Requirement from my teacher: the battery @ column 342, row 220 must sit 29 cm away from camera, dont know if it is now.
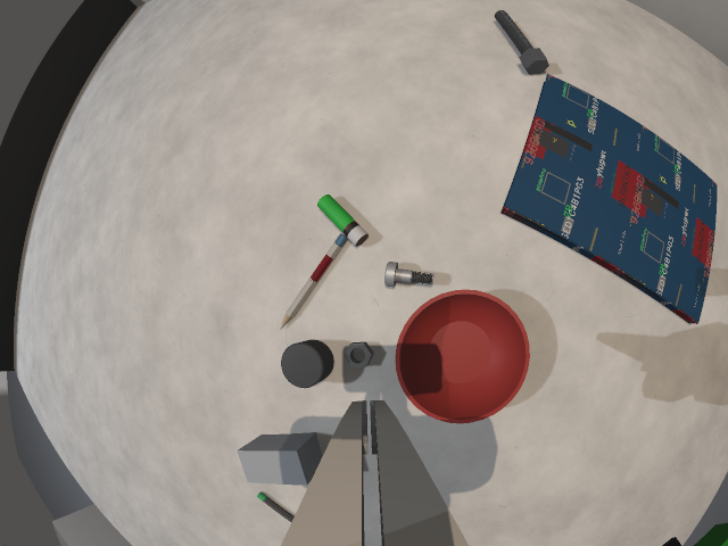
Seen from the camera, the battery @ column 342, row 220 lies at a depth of 24.3 cm.
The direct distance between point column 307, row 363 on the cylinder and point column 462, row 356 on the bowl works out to 11.7 cm.
